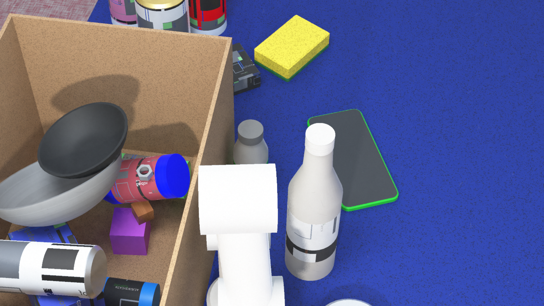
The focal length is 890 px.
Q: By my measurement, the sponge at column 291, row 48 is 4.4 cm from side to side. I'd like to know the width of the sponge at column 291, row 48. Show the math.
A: True span ~ 4.4 cm (from the question)
There's nothing to calculate: the width is 4.4 cm.
